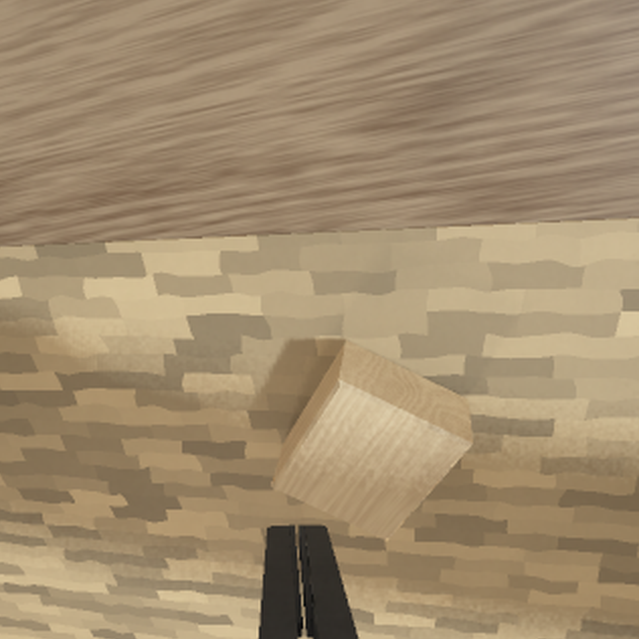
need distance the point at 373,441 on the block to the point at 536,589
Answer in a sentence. My estimate is 116 millimeters.
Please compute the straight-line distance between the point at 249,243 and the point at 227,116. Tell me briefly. approx 38 millimeters
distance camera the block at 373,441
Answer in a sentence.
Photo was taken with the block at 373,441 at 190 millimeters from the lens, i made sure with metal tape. I'll go with the given 190 millimeters.
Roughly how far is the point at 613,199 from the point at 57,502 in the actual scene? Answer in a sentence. It comes to 250 millimeters.
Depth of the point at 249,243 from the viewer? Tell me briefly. 191 millimeters from the camera.
